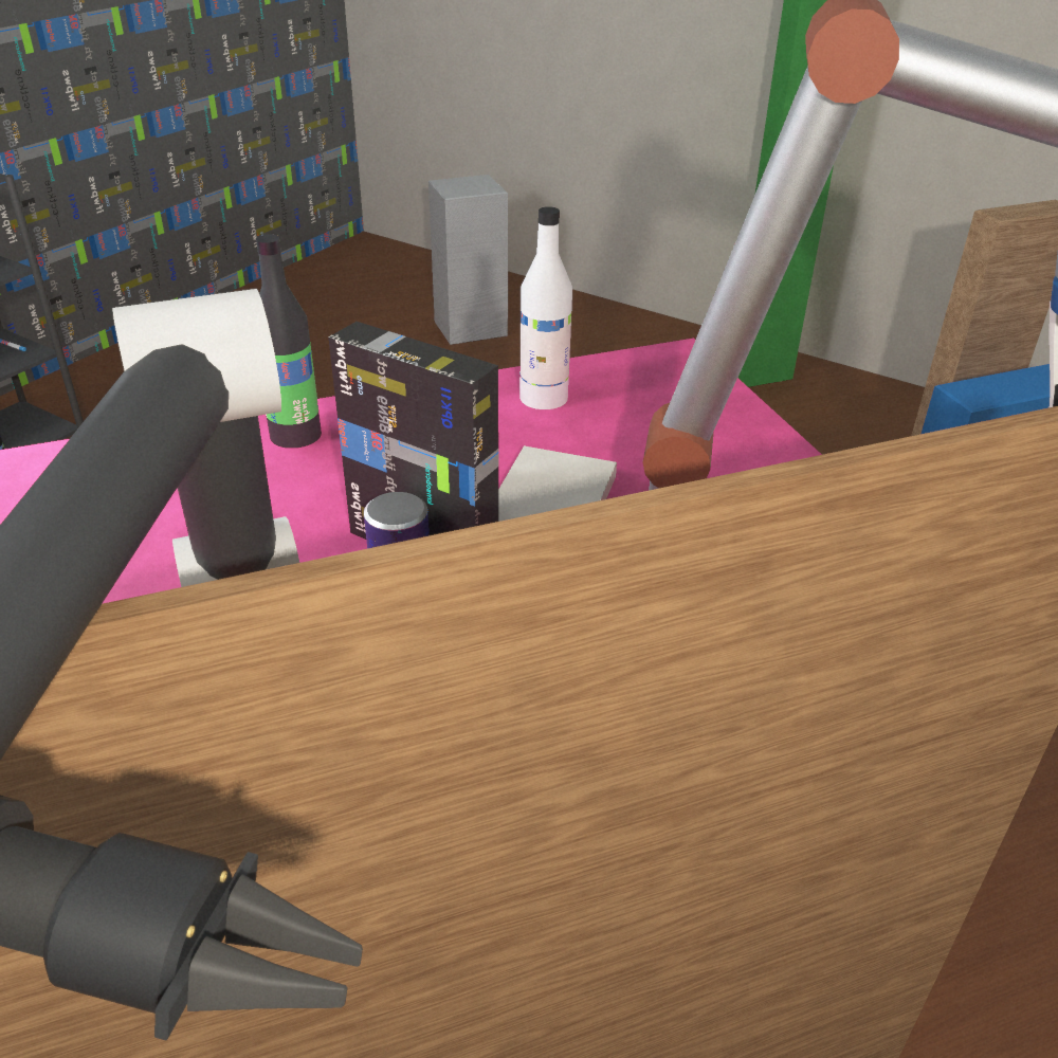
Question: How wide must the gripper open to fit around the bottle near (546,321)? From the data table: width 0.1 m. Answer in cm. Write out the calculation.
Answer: True size ≈ 10.0 cm (as stated)
Answer: 10.0 cm
